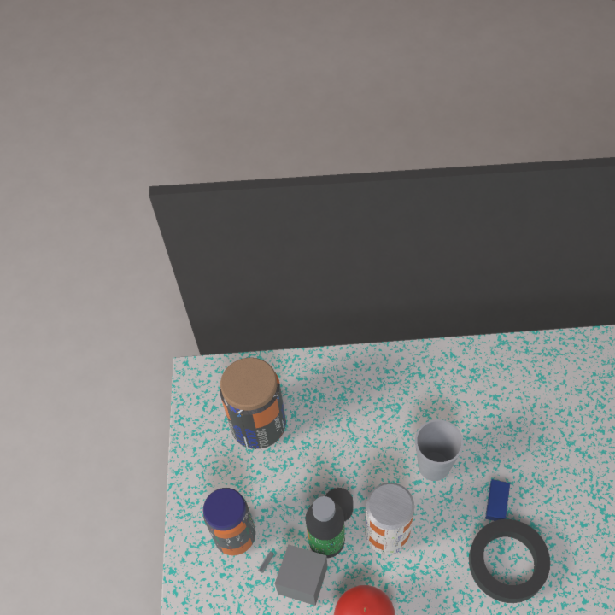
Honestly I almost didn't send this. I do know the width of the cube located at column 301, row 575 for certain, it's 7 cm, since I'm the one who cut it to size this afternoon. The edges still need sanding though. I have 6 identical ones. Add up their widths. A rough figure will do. 42 cm
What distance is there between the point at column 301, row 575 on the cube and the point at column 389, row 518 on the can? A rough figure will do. 17 cm
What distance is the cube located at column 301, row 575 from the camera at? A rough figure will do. 125 cm
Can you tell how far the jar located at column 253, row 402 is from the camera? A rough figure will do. 130 cm
